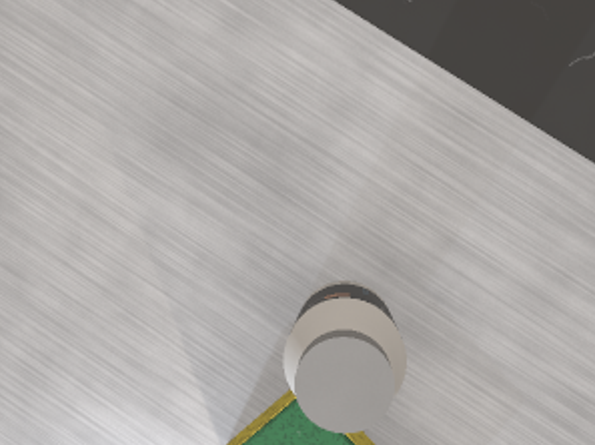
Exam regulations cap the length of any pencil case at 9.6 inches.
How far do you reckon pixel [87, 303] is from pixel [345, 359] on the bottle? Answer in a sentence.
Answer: The distance from pixel [345, 359] on the bottle to pixel [87, 303] is 6.5 inches.
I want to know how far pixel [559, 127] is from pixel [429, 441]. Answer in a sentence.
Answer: The vector from pixel [559, 127] to pixel [429, 441] has a length of 5.8 inches.
